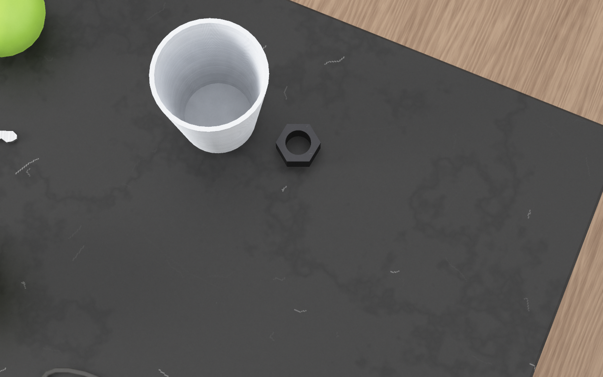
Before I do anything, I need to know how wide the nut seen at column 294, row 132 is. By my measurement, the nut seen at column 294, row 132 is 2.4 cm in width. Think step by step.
Actual span = 2.4 cm (as stated)
Answer: 2.4 cm
